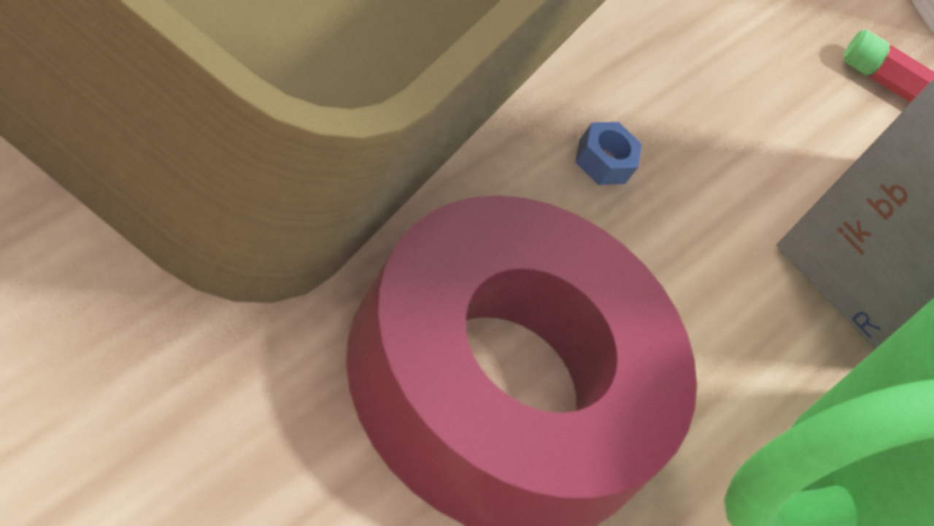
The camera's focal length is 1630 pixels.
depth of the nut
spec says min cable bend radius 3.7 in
roughly 14.7 in
